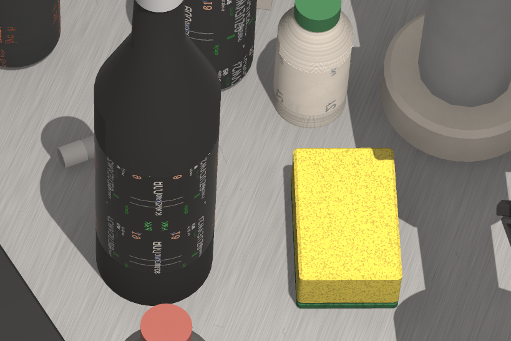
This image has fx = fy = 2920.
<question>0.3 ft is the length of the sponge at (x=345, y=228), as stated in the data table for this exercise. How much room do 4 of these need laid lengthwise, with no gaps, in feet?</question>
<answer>1.2</answer>
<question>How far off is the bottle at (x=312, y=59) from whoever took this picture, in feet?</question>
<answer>5.4</answer>
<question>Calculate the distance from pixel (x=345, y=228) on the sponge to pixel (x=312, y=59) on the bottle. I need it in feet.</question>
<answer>0.3</answer>
